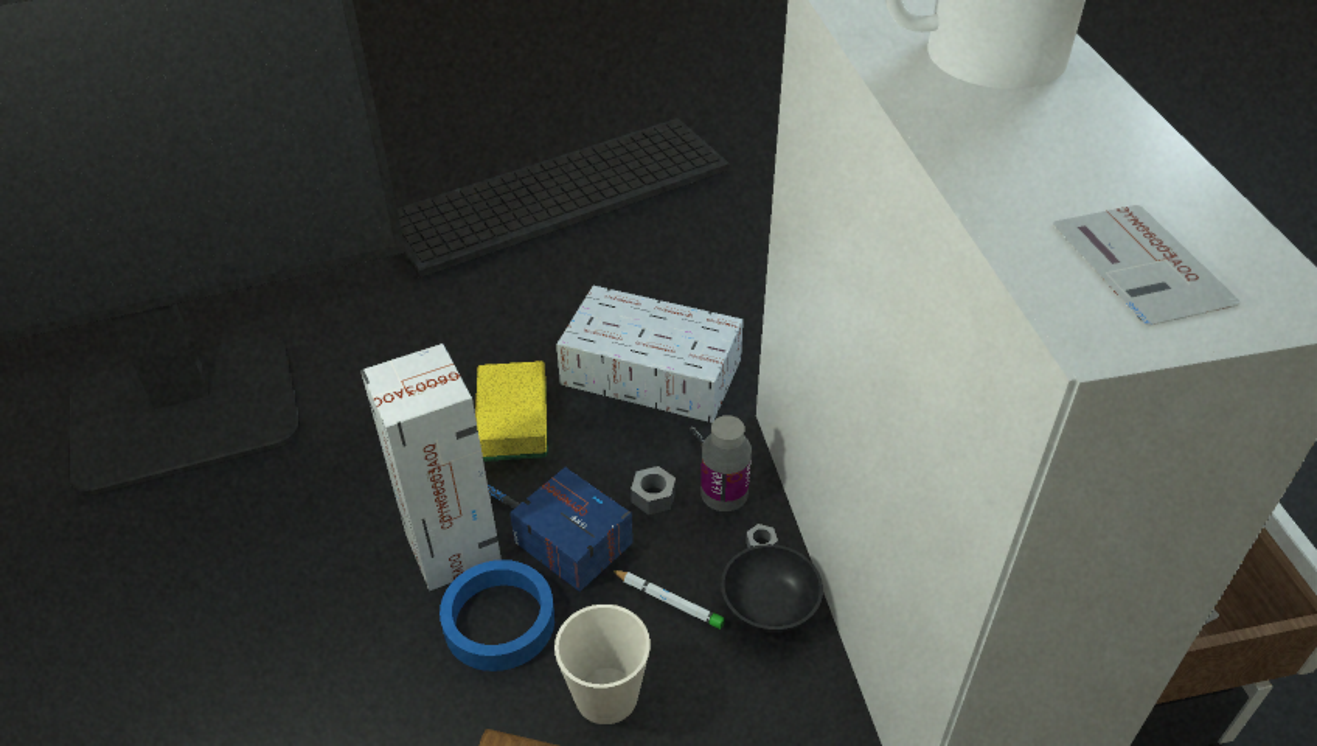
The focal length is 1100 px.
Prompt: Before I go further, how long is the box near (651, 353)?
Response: 17.8 cm.

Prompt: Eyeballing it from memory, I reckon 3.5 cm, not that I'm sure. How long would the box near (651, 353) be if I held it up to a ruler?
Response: 17.8 cm.

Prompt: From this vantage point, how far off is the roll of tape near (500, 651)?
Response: 90.5 cm.

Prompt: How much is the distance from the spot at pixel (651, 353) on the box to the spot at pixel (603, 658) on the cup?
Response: 32.7 cm.

